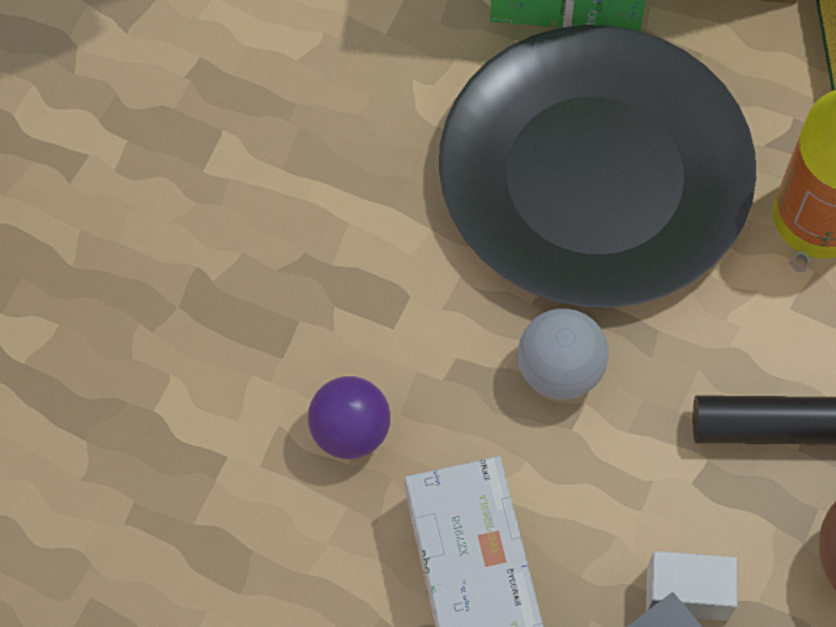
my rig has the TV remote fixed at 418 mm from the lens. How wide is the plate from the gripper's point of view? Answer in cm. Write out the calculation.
Distance from the camera ≈ 95.5 cm
Edges: (439, 165), (755, 165)
Apparent size = 755 - 439 = 316 px
Focal length ≈ 1750 px
Real size = distance from the camera × apparent size / focal length = 95.5 × 316 / 1750 = 17.2 cm
